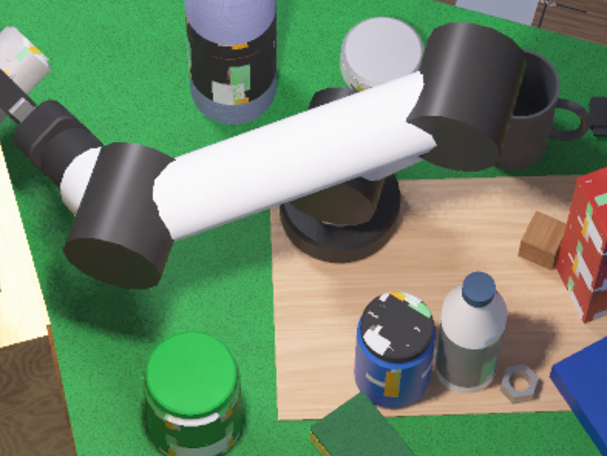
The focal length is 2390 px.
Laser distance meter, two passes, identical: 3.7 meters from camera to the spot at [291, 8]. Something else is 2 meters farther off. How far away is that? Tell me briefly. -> That would be 5.7 meters.
